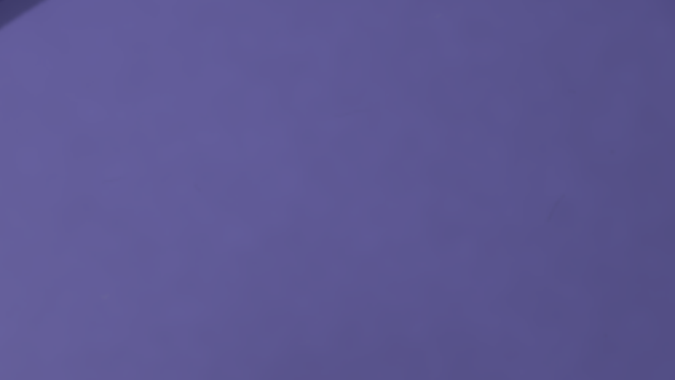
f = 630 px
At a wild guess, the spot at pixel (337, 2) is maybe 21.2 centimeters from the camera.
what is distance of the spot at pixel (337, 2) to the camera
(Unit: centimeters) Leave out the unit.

19.5

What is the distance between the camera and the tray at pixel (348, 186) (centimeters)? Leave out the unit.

17.4

